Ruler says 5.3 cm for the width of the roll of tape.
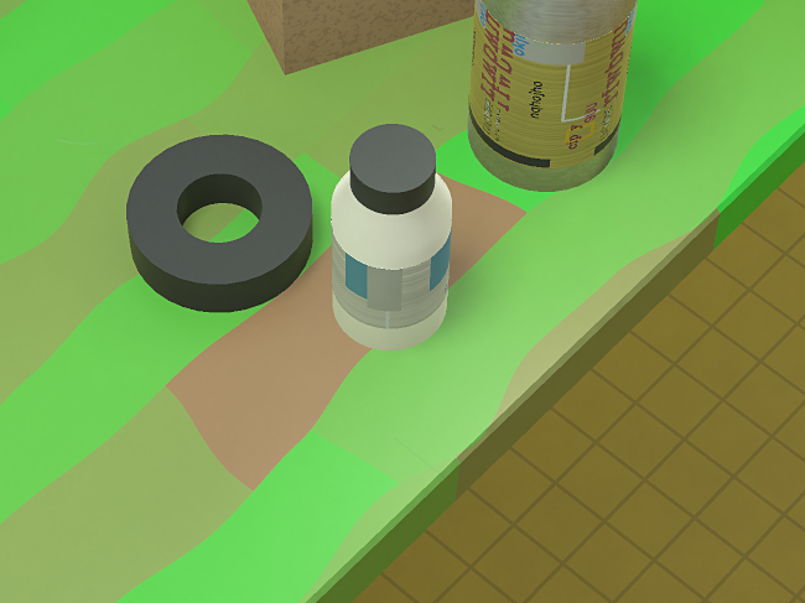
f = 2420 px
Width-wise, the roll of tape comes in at 5.3 cm.
